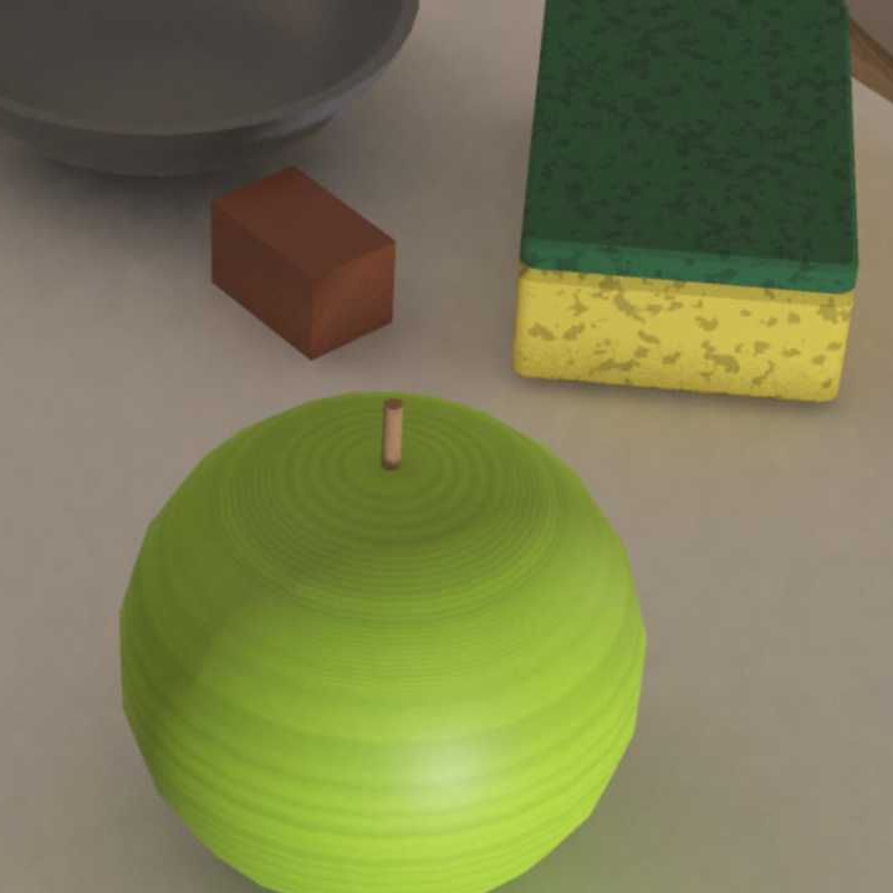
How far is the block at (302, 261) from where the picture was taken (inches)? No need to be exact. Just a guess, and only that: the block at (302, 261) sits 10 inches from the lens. around 21 inches
